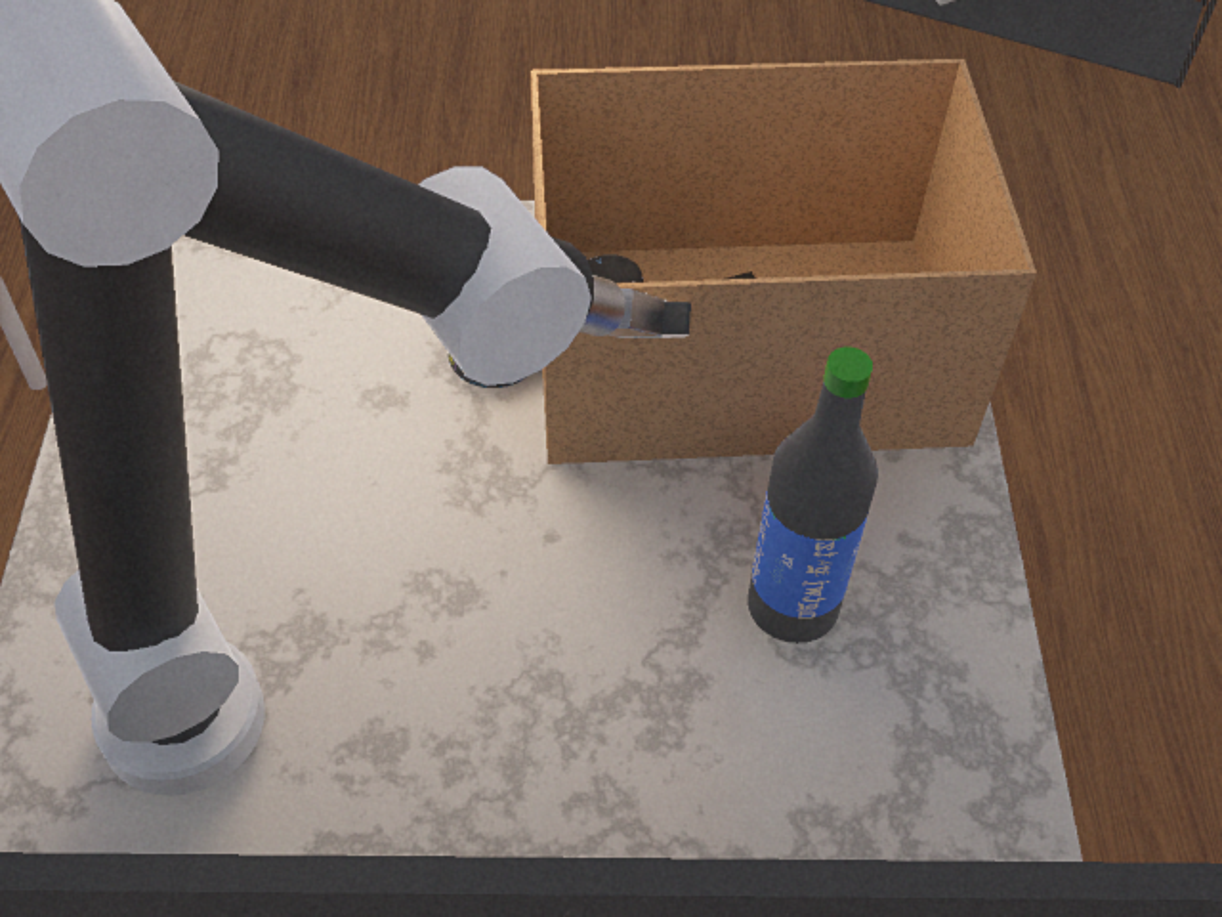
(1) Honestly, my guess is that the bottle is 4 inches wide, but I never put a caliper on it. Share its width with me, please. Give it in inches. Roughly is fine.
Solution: approx. 3 inches
